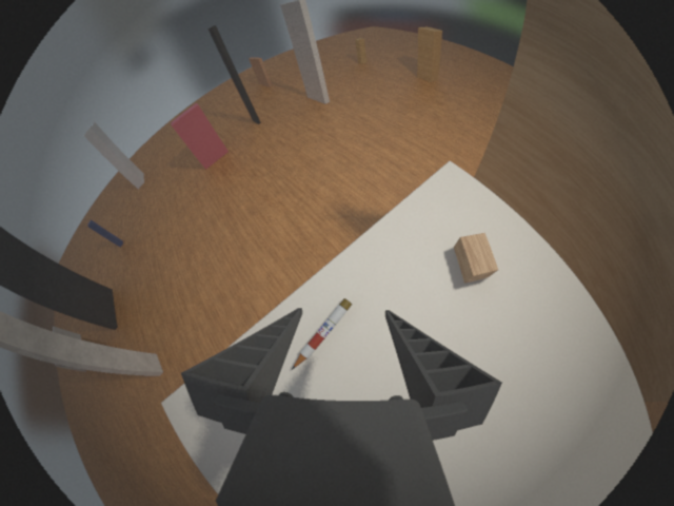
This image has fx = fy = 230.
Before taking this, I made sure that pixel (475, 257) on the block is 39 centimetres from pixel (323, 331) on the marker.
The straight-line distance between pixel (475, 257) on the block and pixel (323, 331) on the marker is 39 centimetres.
